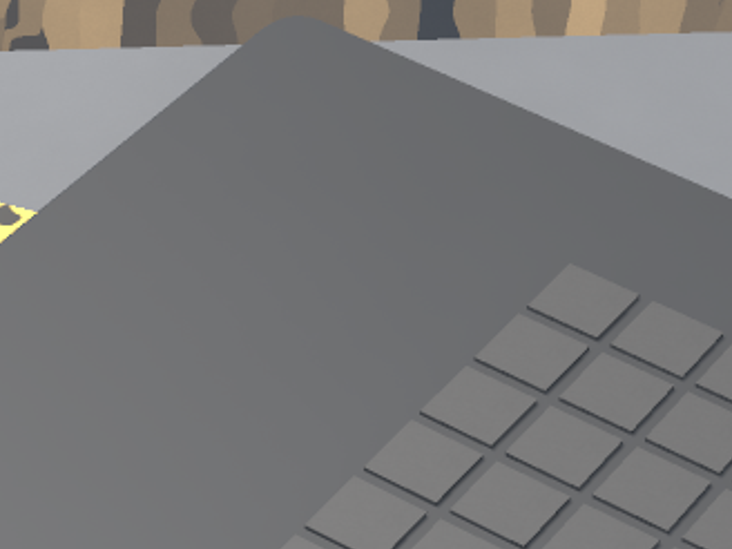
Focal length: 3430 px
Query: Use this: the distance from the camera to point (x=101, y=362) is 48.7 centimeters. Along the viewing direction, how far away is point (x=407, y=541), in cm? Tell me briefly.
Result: It's 46.2 centimeters away.
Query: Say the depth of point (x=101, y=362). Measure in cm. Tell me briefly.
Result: 48.7 centimeters, going by the figure you gave.
